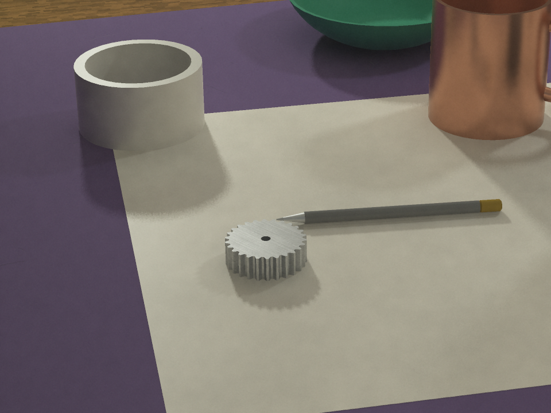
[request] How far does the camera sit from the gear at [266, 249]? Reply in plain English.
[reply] 33.4 in or so.
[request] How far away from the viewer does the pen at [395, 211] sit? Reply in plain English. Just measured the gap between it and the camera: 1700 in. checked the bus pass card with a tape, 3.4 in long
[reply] It looks closer to 35.8 in, so I'd double-check that 1700 in.
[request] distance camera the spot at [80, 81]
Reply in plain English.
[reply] The spot at [80, 81] sits about 39.6 in away.
